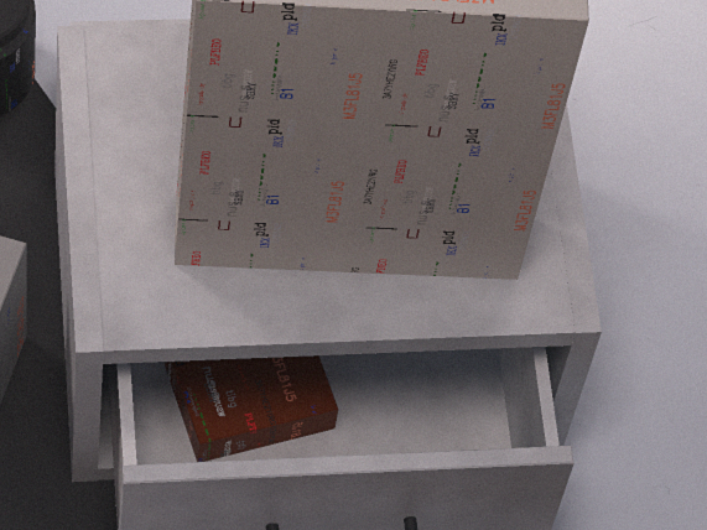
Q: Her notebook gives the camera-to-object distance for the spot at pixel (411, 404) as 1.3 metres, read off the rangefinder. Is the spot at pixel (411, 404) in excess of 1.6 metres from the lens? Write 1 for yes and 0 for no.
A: 0
